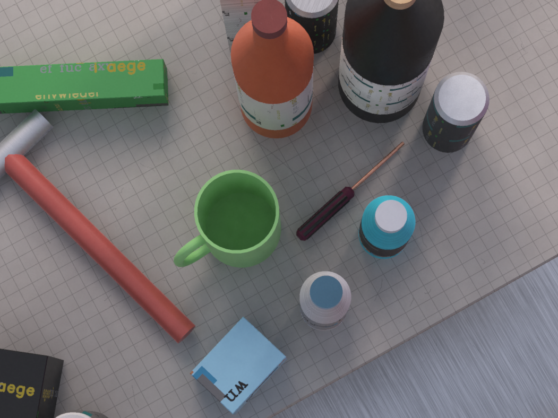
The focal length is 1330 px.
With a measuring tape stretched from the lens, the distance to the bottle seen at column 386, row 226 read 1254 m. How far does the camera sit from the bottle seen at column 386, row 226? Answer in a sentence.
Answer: About 1254 millimetres, going by the photo. Is 1254 m a typo?
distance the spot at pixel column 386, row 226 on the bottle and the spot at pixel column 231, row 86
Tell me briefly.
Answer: Close to 259 millimetres.
